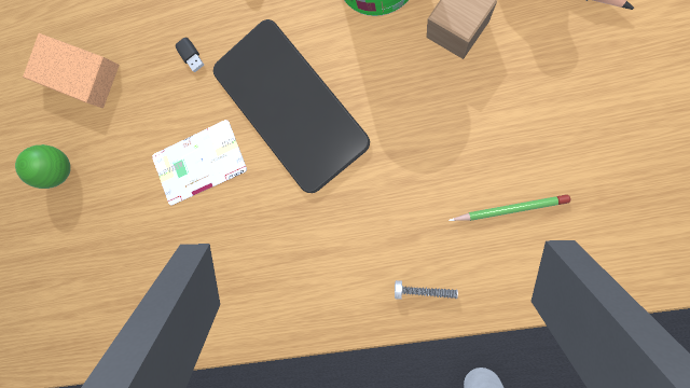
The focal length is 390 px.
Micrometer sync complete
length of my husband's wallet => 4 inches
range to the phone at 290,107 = 14 inches.
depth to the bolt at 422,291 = 13 inches.
